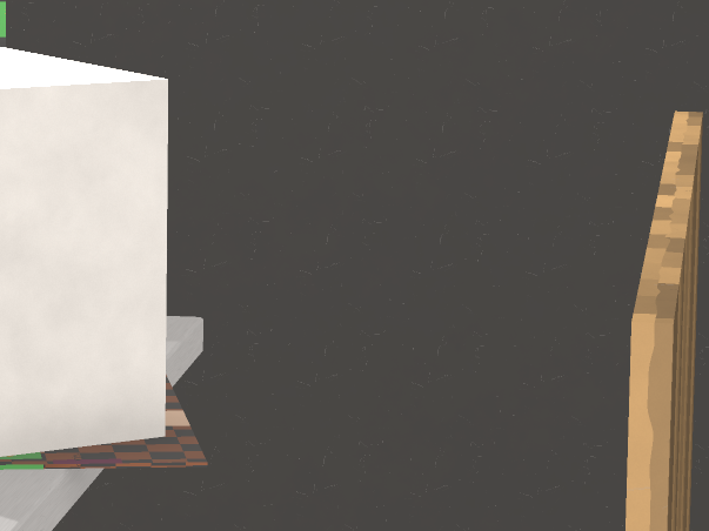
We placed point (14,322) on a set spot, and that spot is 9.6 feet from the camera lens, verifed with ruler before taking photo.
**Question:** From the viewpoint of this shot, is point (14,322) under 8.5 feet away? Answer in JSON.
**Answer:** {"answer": false}

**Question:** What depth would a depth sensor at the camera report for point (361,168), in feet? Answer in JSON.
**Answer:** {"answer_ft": 22.3}

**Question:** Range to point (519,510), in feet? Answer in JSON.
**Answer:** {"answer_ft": 22.7}

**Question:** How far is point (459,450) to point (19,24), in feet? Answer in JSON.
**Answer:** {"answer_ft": 3.9}

